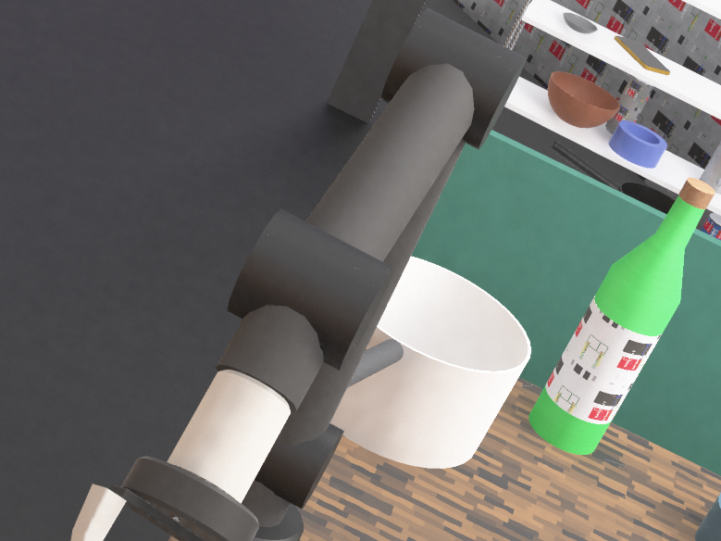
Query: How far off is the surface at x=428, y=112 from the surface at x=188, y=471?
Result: roughly 31.7 cm
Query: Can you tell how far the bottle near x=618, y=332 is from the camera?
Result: roughly 179.1 cm
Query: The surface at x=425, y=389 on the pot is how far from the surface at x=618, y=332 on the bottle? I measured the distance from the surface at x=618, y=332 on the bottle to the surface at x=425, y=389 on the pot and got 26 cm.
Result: 26 cm
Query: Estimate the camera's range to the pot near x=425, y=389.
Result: roughly 179.2 cm
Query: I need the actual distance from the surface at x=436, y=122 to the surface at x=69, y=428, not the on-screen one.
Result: roughly 217.7 cm
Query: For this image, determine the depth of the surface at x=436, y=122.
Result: roughly 130.2 cm
